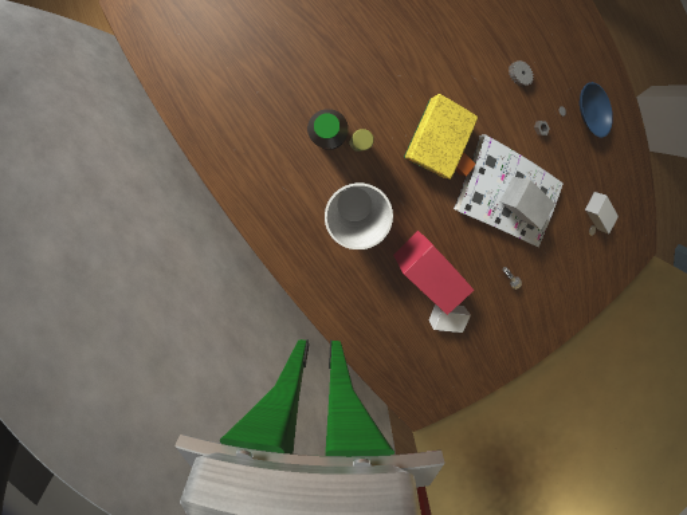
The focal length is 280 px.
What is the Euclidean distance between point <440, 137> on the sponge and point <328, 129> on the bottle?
Roughly 173 mm
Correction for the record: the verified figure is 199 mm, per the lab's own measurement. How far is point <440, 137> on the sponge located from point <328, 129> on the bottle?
199 mm
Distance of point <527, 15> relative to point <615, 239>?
Roughly 644 mm
